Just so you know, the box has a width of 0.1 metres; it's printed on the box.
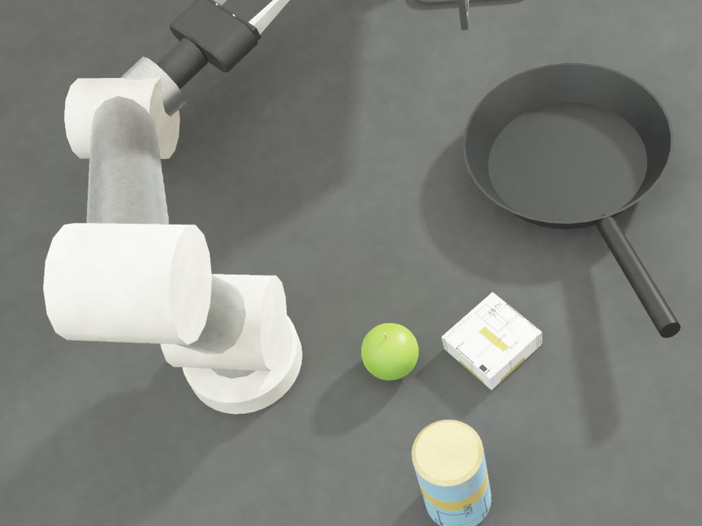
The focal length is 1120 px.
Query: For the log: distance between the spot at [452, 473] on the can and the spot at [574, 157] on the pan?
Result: 0.593 metres
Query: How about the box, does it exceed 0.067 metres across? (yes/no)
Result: yes
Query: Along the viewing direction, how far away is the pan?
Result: 1.634 metres
